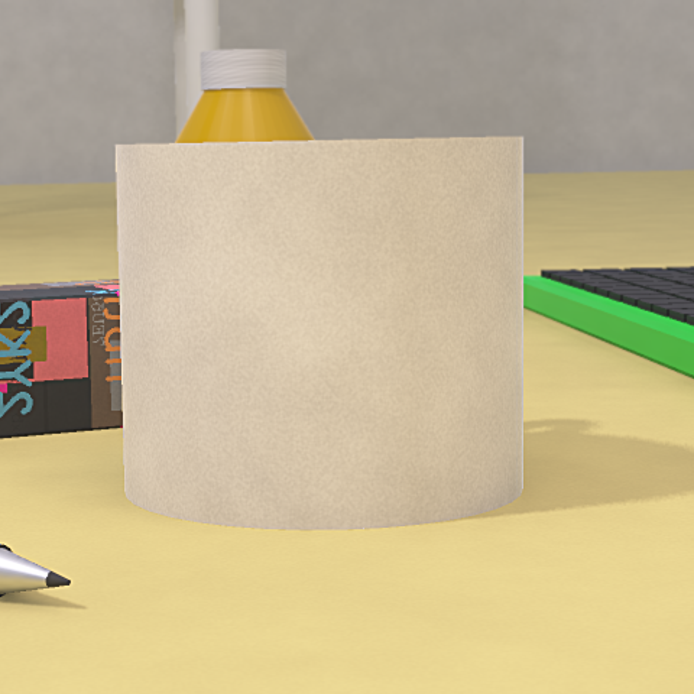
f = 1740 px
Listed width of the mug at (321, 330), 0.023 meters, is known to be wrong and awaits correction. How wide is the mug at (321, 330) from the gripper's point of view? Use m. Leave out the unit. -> 0.085
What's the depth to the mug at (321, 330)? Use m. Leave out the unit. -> 0.34
